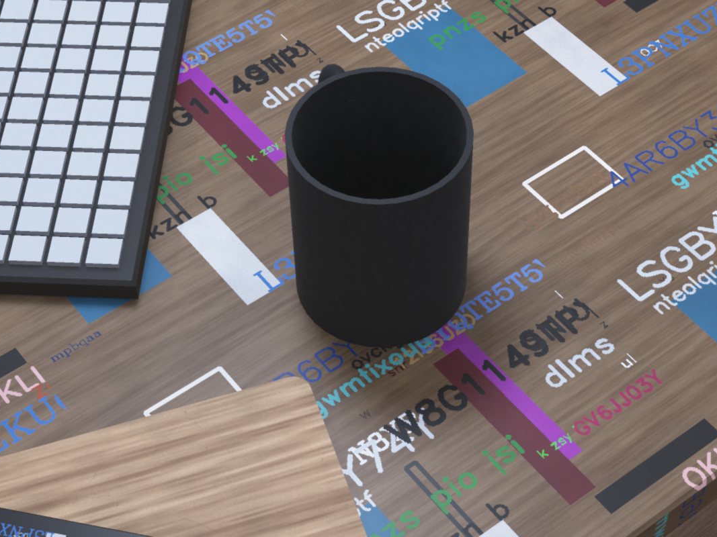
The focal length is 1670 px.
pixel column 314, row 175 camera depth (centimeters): 80.3
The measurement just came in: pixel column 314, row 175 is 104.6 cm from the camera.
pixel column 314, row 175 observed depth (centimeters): 104.6
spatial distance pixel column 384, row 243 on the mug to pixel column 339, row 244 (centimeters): 2.8
